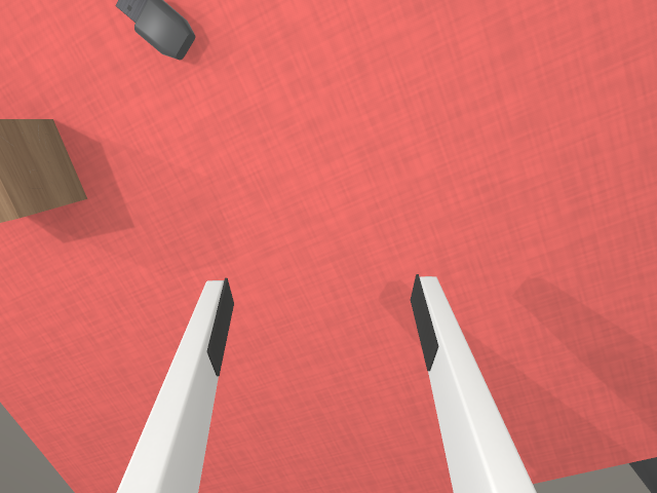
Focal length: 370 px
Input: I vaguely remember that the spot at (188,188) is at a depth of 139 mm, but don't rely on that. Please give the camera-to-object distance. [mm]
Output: I'd estimate 193 mm.
